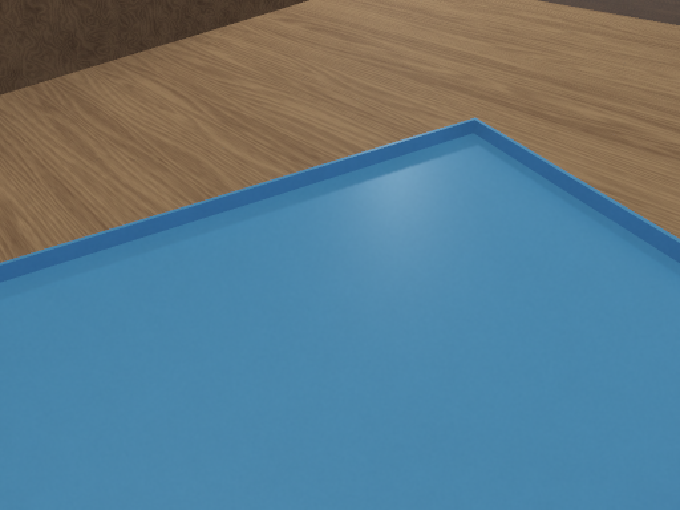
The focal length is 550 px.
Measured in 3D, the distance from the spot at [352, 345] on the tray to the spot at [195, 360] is 6 cm.
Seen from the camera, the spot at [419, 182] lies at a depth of 30 cm.
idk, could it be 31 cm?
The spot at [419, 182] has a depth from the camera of 30 cm.
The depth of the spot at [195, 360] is 21 cm.
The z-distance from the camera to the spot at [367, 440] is 18 cm.
